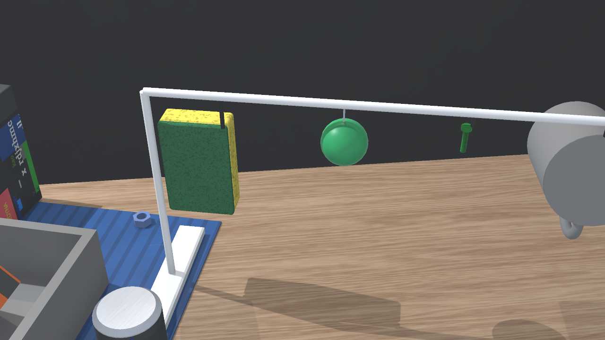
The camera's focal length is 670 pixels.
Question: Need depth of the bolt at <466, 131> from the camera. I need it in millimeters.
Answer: 576 millimetres

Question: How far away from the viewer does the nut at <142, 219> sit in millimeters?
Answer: 806 millimetres

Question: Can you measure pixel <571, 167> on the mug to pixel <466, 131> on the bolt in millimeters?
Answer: 97 millimetres

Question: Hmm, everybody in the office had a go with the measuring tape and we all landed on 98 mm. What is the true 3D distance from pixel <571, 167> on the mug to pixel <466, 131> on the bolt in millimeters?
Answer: 98 millimetres

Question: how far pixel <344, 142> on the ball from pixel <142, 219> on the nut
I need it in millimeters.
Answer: 333 millimetres

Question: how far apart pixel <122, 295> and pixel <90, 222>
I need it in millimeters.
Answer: 316 millimetres

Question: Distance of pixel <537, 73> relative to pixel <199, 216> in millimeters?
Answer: 675 millimetres

